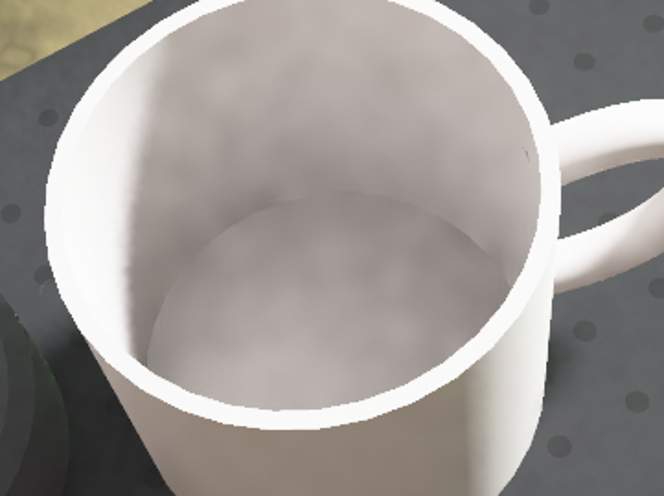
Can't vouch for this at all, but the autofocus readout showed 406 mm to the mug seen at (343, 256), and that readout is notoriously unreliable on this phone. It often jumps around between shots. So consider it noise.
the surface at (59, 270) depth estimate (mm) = 249
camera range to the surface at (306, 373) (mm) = 314
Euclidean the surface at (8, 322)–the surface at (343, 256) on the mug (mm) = 72
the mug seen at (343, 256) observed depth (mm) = 326
